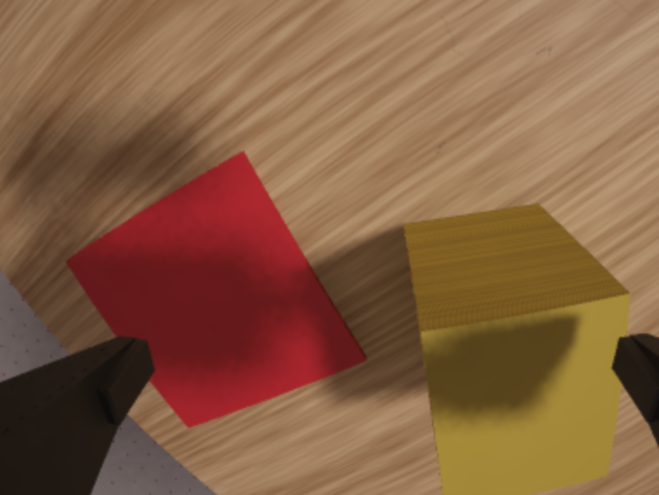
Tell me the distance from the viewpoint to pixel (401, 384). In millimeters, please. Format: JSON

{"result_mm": 175}

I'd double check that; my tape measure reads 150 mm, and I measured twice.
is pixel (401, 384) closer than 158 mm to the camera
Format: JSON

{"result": true}

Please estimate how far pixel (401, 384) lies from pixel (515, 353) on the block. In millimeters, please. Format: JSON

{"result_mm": 75}

